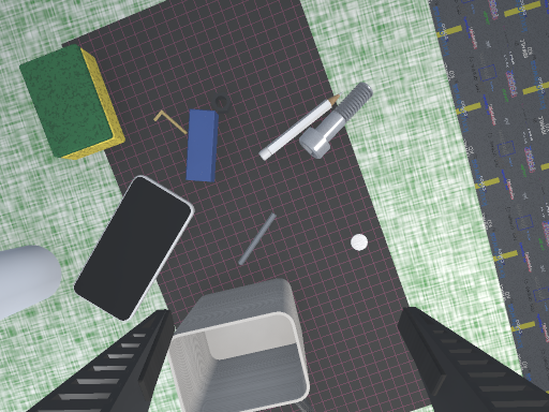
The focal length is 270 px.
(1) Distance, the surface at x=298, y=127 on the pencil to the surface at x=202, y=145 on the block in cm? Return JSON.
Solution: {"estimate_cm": 10.4}
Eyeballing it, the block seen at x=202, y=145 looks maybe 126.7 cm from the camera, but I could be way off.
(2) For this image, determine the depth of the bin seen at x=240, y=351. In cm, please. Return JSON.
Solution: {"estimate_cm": 30.8}
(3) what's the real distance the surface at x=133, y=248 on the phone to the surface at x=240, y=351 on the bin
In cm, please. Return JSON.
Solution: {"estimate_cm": 17}
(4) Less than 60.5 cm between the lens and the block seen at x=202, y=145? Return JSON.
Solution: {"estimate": true}
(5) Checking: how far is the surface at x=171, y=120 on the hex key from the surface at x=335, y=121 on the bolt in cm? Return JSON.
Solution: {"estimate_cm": 17.8}
